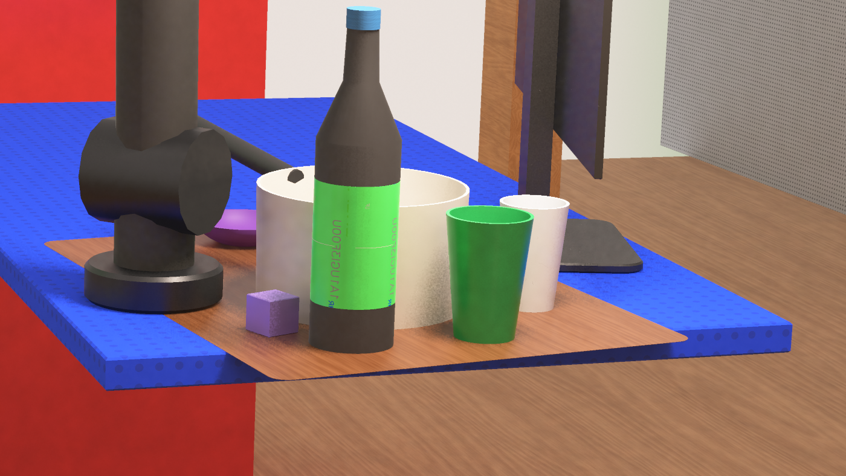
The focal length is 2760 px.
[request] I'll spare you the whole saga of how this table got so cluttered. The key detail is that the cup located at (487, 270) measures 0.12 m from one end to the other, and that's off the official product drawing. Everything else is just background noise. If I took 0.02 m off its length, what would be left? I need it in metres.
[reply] 0.1
